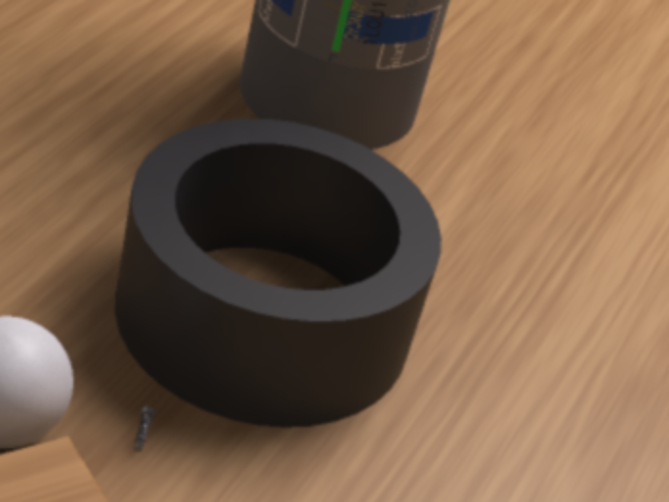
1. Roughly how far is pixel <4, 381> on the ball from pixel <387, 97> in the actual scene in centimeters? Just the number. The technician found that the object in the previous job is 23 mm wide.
22.9
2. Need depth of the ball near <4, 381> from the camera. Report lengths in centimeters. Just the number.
46
